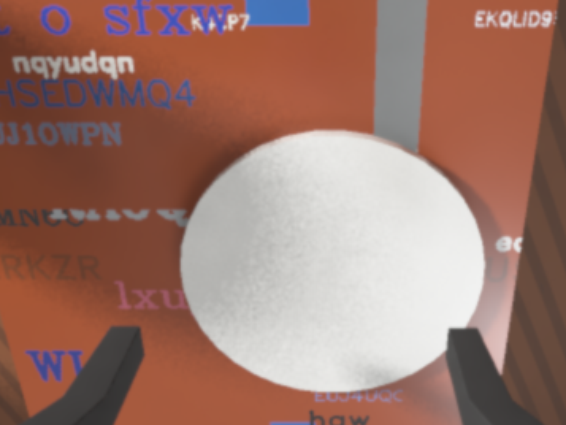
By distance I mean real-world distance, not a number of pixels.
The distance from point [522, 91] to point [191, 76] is 86mm.
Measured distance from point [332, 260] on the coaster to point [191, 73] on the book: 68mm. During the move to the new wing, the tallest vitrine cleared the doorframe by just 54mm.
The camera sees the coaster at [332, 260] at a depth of 178mm.
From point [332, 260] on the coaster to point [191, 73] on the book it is 68mm.
